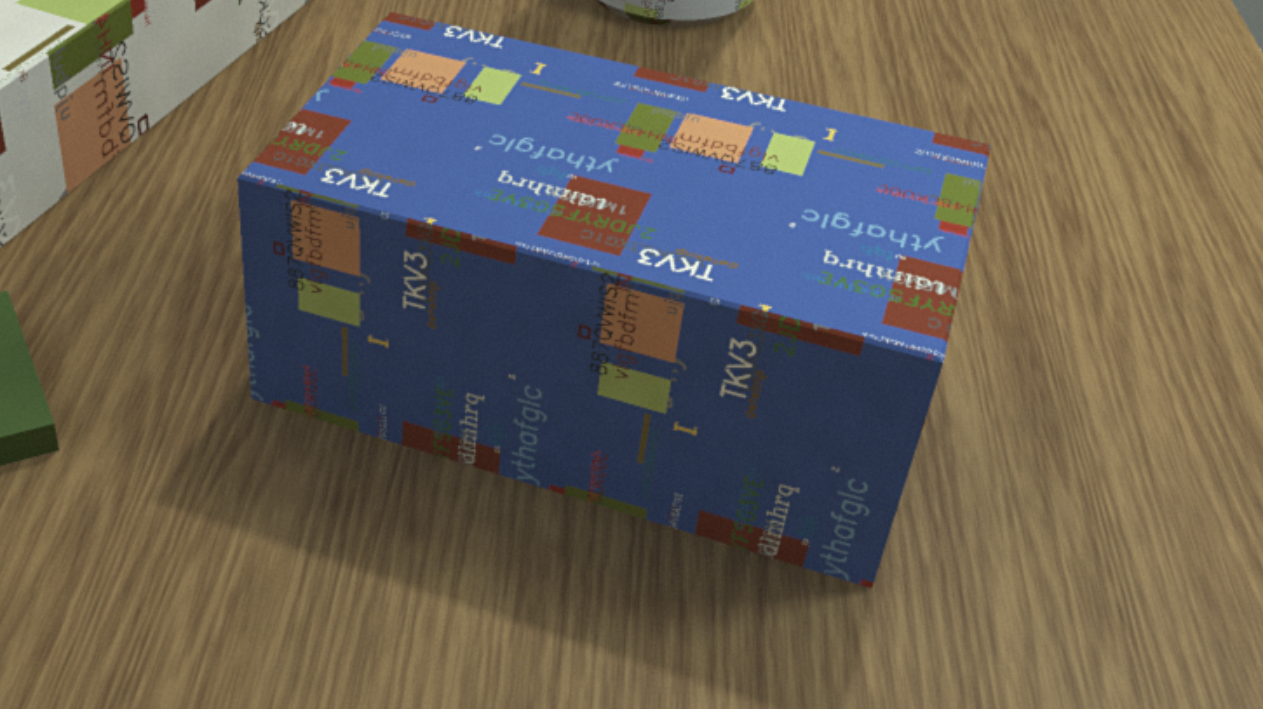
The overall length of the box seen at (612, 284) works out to 157mm.
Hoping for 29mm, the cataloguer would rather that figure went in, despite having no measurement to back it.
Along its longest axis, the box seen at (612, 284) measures 157mm.
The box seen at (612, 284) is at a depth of 321mm.
